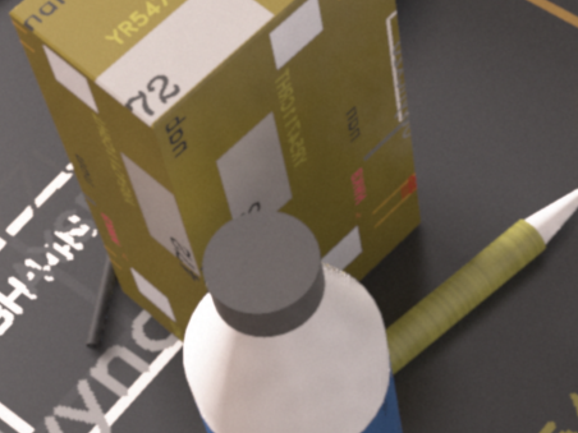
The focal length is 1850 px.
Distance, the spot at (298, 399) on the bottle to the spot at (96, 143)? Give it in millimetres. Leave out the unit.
104
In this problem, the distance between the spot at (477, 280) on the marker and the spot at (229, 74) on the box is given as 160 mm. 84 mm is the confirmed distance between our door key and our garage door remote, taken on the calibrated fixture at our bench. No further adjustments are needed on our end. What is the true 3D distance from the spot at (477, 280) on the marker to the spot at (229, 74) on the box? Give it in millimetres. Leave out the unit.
160
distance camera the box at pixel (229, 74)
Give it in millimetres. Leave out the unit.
507
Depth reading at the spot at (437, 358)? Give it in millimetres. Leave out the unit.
632
